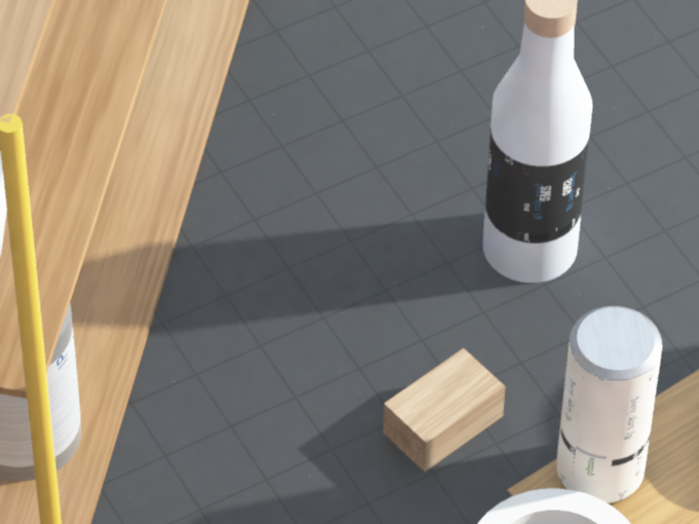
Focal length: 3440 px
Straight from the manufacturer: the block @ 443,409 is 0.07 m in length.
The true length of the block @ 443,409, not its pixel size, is 0.07 m.
